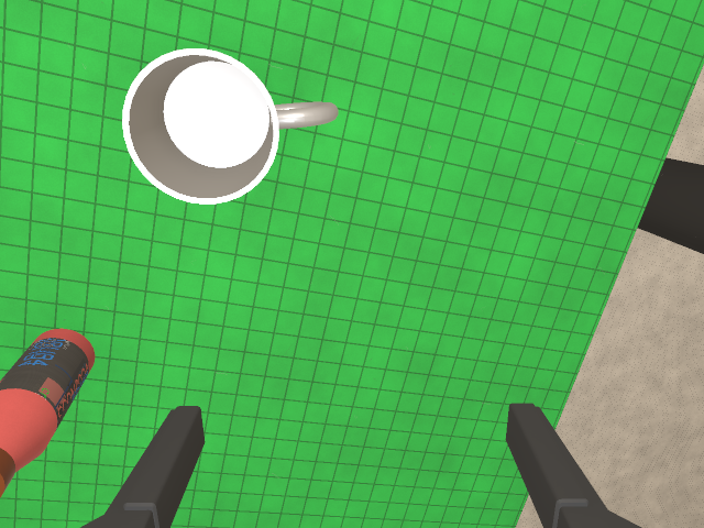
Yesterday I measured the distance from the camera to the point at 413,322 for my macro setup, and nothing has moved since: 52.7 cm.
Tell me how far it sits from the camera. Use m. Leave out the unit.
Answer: 0.527
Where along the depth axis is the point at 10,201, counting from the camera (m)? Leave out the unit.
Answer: 0.427
